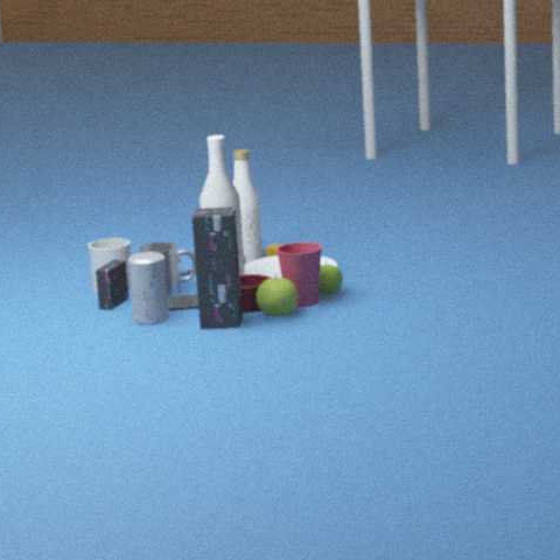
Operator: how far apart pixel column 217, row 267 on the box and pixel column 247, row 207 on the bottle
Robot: 0.42 metres
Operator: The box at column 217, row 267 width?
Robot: 0.07 metres
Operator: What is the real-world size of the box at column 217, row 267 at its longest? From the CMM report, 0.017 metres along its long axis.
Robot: I think there's been a mix-up: it looks like 0.22 metres, not 0.017 metres.
